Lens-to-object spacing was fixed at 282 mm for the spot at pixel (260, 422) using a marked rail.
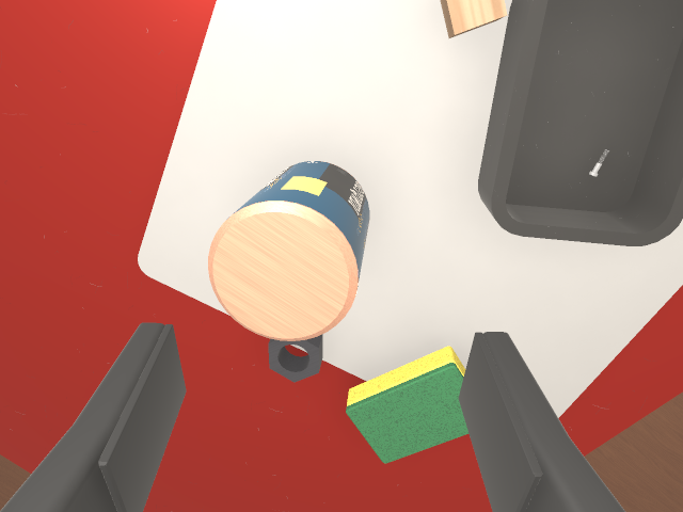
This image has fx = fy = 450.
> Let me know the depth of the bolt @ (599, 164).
197 mm
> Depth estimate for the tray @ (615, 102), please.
190 mm
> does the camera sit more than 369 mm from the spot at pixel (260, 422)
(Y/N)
N
